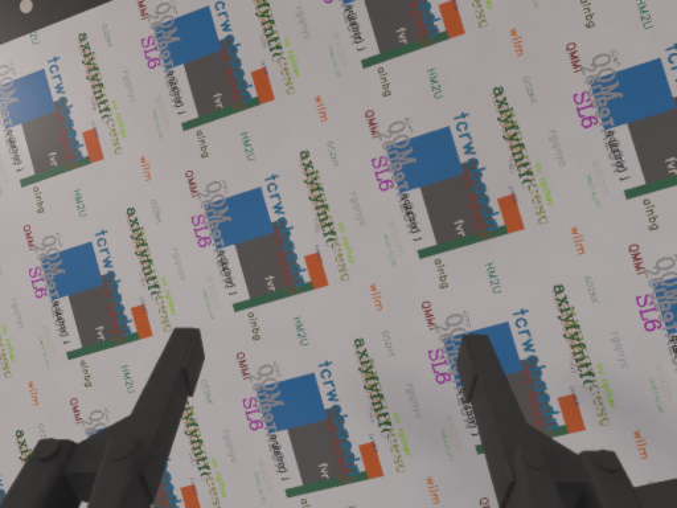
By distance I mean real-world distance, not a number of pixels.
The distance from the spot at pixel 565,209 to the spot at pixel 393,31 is 8.2cm.
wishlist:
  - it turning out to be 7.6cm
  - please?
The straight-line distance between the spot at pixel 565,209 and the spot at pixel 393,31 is 8.2cm.
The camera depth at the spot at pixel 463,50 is 15.9cm.
